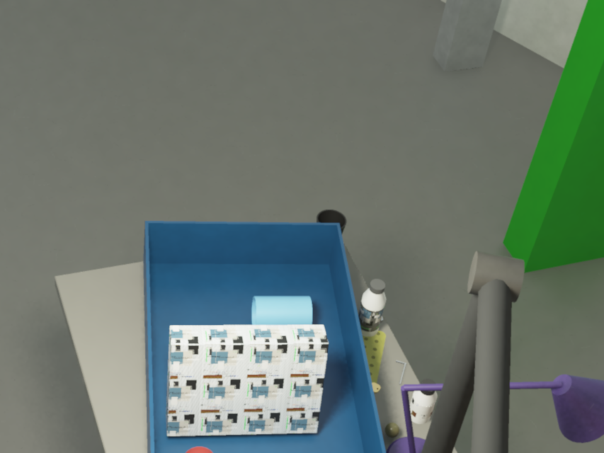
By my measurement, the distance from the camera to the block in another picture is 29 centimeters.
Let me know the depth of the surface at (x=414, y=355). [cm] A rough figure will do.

326

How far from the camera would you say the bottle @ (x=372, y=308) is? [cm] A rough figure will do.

221

